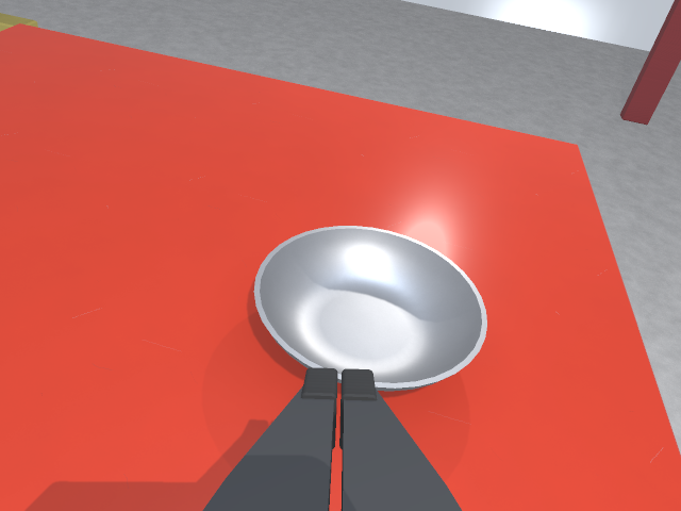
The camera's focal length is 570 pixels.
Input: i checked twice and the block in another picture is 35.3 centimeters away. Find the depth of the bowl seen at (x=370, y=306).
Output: roughly 34.3 centimeters
